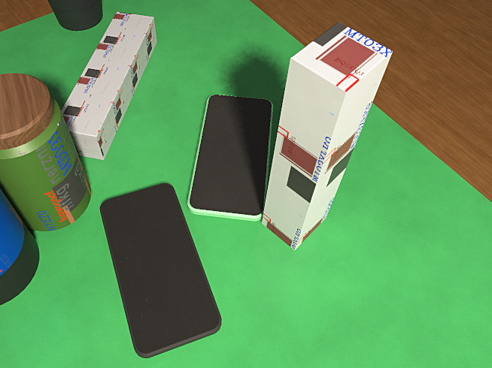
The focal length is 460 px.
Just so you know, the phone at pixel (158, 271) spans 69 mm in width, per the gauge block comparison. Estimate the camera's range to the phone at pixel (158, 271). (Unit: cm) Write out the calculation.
Real size ≈ 6.9 cm (your figure)
Edges: (117, 282), (197, 253)
Size in pixels = √((197 - 117)² + (282 - 253)²) = 85 px
Depth = focal length · real size / size in pixels = 460 · 6.9 / 85 = 37.3 cm
